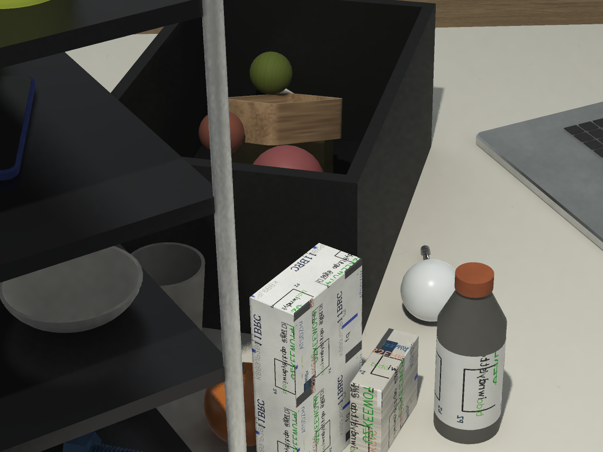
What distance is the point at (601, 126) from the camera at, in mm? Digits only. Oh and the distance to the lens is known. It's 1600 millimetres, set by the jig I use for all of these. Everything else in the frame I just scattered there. 1600
